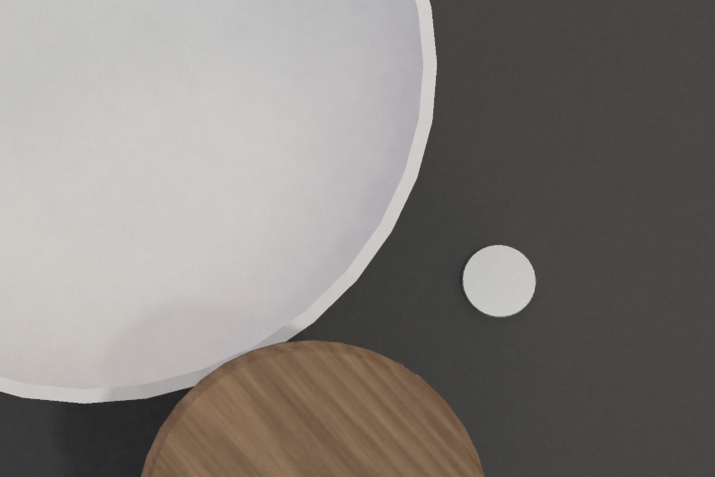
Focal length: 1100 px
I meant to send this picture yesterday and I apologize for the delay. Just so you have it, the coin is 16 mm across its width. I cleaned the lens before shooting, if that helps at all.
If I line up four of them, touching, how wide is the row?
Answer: 64 mm
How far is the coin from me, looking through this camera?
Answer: 241 mm
